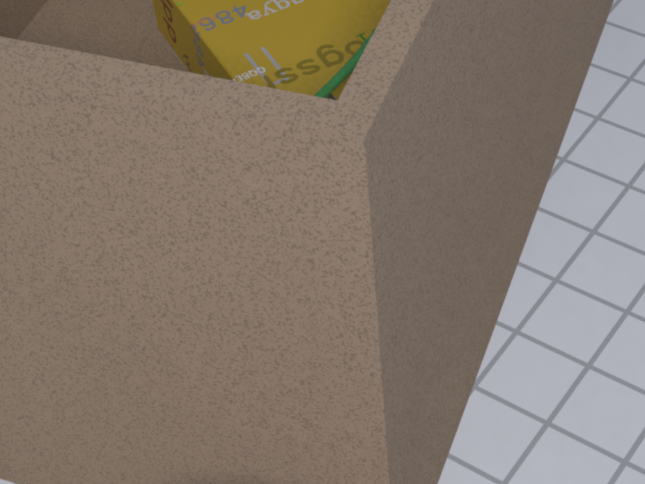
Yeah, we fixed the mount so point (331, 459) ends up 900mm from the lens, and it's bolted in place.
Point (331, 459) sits 900mm from the camera.
